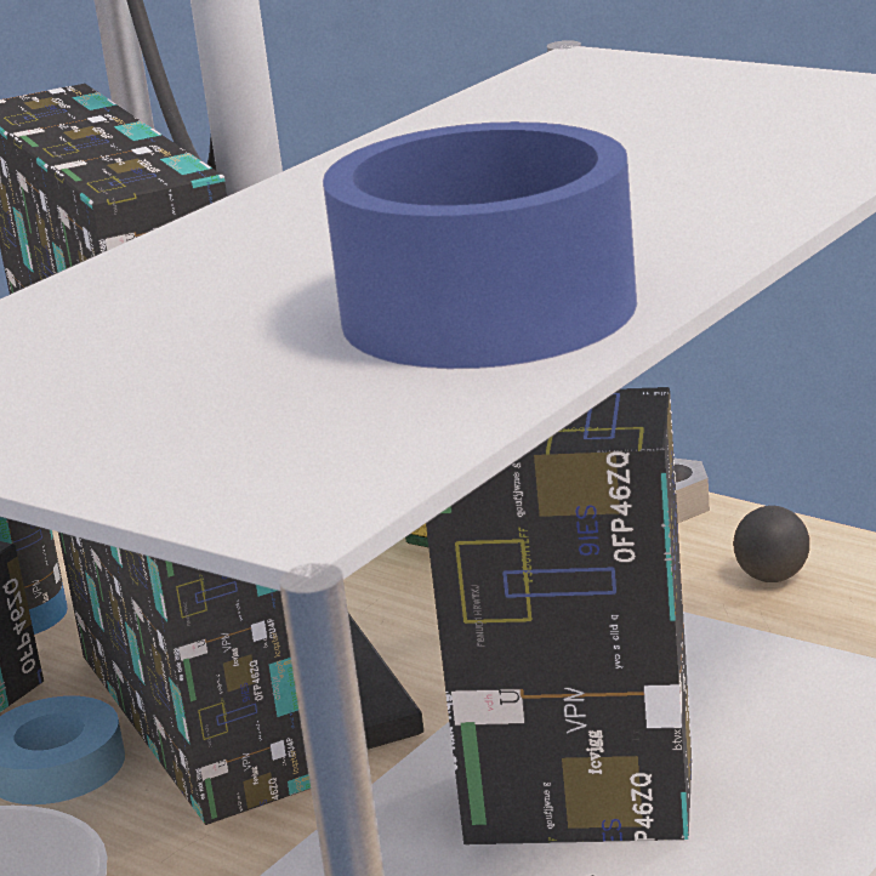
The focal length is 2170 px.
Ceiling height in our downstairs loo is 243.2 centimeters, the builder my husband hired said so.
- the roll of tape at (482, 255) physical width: 9.1 centimeters
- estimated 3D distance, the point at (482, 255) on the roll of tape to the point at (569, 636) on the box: 27.1 centimeters
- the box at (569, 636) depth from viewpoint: 87.1 centimeters
